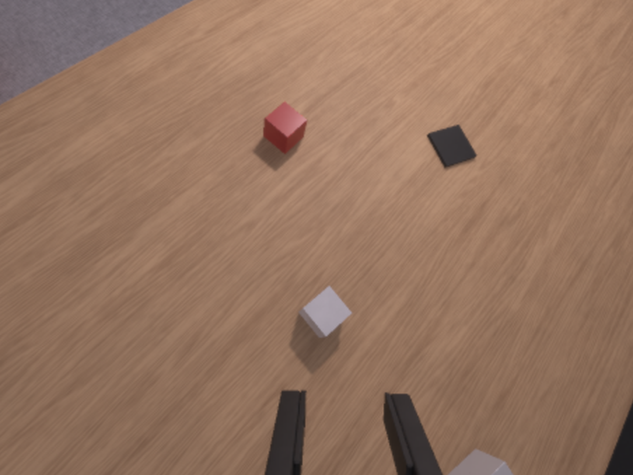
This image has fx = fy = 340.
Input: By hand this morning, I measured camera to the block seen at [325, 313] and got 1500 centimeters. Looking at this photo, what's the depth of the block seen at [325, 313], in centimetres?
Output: I think there's been a mix-up: it looks like 35.3 centimeters, not 1500 centimeters.
